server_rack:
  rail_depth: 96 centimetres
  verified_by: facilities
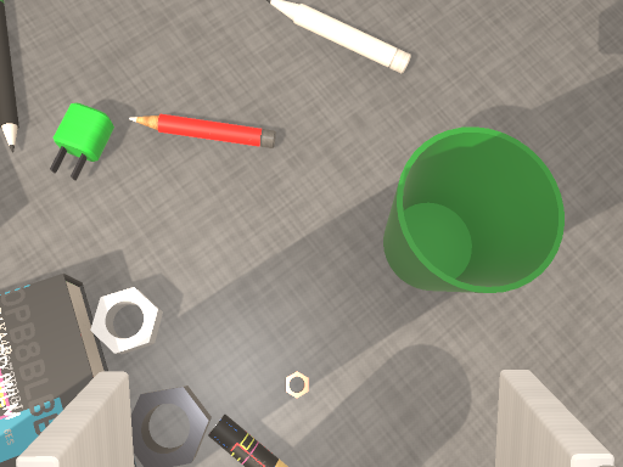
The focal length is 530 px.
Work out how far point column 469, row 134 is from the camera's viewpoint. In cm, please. 26.9
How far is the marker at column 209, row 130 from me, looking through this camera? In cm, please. 33
